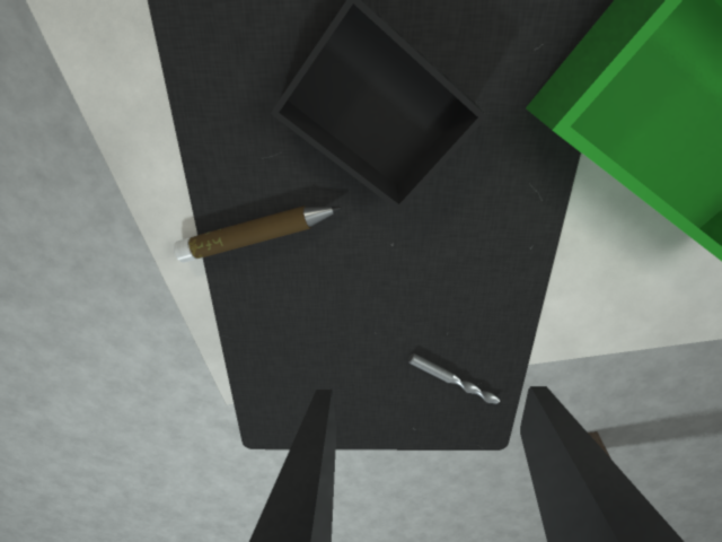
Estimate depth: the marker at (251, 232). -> 35.4 cm
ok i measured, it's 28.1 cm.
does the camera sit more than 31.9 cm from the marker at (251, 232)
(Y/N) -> N
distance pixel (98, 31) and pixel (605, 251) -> 31.8 cm
